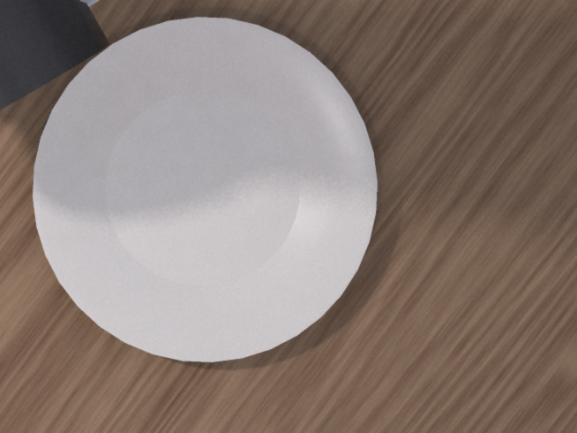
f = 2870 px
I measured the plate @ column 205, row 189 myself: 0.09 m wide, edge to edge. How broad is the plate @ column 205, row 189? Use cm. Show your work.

Physical size = 9.0 cm (your figure)
Answer: 9.0 cm
